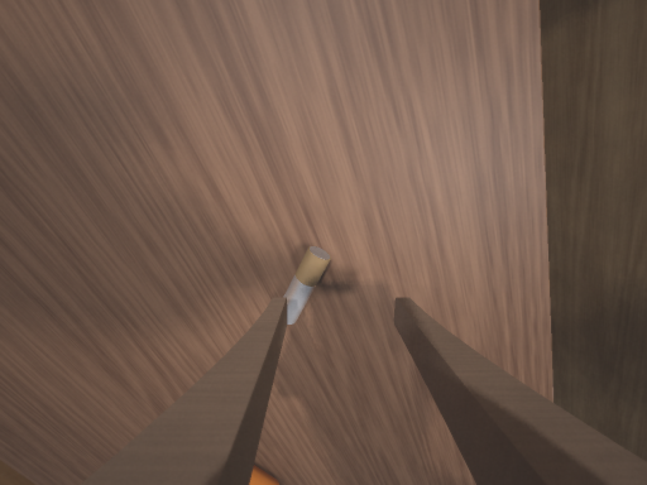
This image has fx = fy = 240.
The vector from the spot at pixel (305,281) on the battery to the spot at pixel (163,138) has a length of 10.4 cm.
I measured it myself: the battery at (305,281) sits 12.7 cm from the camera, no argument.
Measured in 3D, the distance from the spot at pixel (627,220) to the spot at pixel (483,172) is 35.2 cm.
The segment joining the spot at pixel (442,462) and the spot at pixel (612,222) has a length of 37.1 cm.
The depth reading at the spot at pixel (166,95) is 10.8 cm.
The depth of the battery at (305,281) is 12.7 cm.
